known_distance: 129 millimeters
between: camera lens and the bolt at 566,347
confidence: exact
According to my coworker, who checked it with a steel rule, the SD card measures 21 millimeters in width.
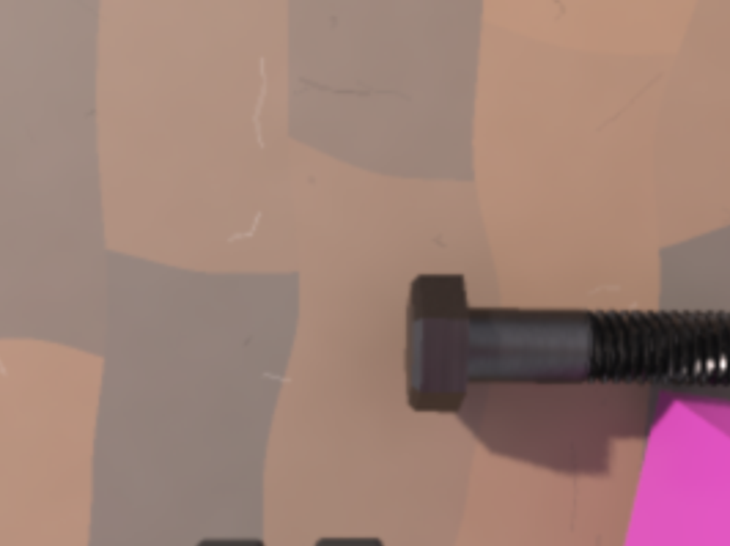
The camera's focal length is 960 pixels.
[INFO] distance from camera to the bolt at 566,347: 129 millimeters
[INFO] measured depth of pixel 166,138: 139 millimeters
